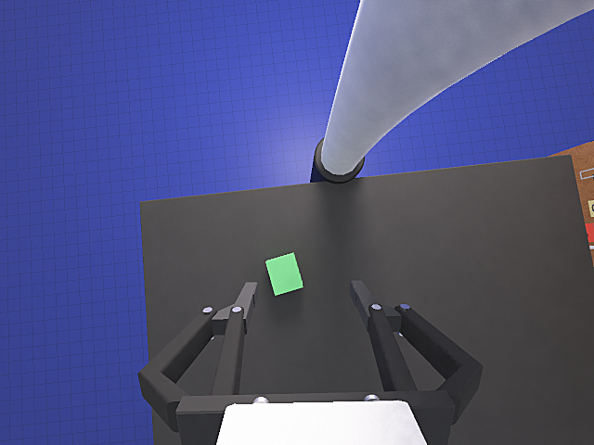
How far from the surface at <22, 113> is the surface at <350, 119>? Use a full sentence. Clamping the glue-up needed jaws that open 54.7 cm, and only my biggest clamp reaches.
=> The distance from the surface at <350, 119> to the surface at <22, 113> is 186.8 cm.
